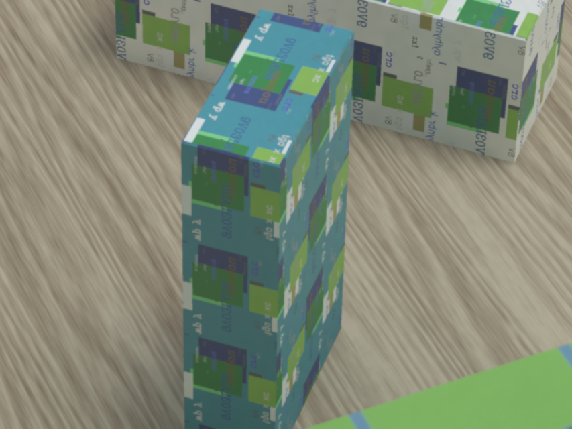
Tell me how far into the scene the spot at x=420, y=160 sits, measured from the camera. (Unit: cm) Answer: around 124.1 cm
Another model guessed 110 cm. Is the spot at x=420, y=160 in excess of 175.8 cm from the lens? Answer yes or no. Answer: no
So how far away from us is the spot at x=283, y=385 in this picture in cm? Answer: around 107.8 cm
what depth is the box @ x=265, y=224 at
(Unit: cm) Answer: around 100.8 cm
